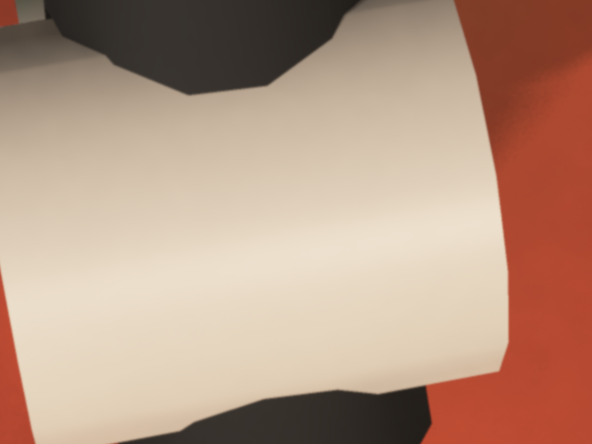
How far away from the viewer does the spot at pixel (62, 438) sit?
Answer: 24.7 inches
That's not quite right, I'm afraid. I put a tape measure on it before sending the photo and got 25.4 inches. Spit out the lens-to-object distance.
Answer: 25.4 inches
